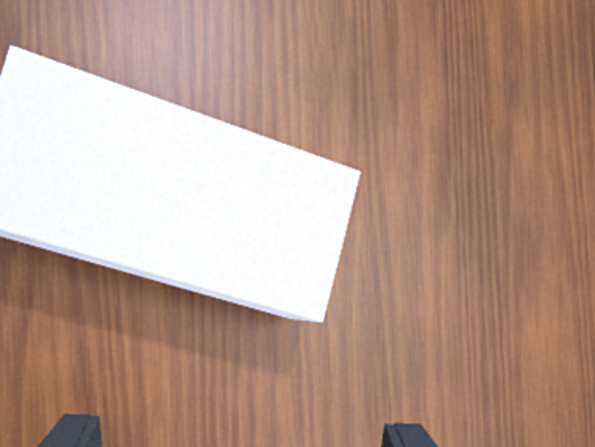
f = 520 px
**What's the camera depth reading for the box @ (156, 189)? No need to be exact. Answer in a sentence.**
Measured from the camera, the box @ (156, 189) is 8 inches away.

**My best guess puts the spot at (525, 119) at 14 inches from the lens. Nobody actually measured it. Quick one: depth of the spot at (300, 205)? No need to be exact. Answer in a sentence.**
Along the camera's viewing axis, the spot at (300, 205) is 9 inches out.

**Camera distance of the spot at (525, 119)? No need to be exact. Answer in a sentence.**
The depth at the spot at (525, 119) is 13 inches.

